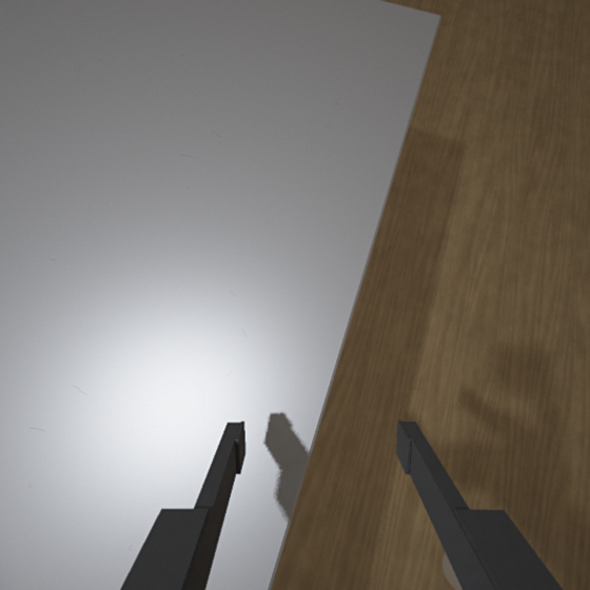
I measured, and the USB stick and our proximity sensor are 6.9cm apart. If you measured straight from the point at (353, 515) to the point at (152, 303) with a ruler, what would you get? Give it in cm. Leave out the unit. 79.3
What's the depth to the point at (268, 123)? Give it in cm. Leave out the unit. 28.6
